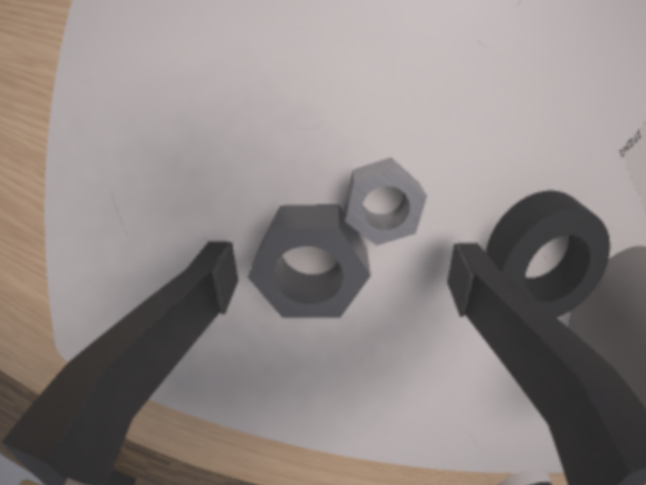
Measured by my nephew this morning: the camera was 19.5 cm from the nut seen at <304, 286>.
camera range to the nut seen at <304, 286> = 19.5 cm
